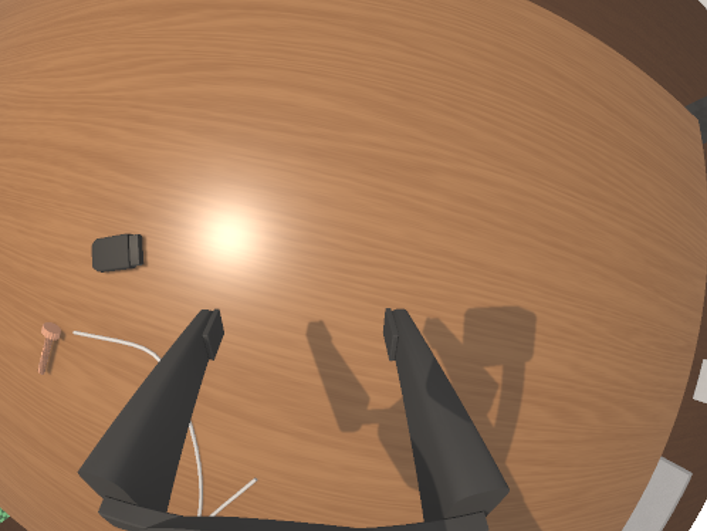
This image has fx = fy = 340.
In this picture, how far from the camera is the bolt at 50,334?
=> Roughly 0.2 m.
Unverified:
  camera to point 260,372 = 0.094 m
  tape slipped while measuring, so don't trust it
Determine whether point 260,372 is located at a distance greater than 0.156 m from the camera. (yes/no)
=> Yes.
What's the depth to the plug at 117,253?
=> Roughly 0.213 m.
